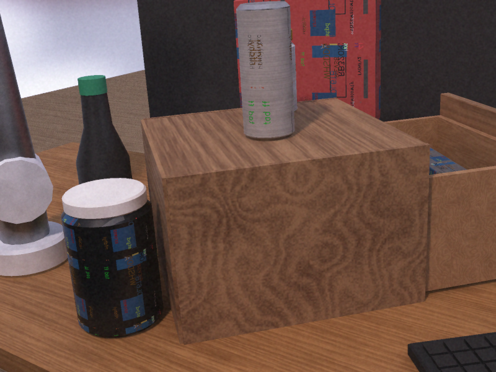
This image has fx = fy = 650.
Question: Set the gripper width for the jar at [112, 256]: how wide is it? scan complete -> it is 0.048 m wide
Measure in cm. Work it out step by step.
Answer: True size ~ 4.8 cm (as stated)
So the width is 4.8 cm.
